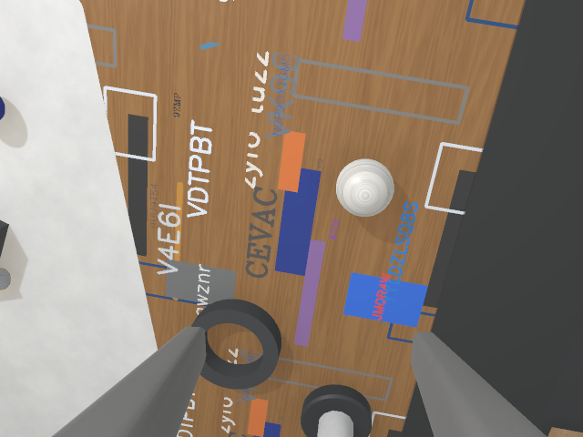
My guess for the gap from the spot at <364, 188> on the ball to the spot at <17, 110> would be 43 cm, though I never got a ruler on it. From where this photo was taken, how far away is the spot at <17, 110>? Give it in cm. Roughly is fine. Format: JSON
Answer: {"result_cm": 46}
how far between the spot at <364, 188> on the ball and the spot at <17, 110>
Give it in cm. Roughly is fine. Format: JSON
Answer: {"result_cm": 38}
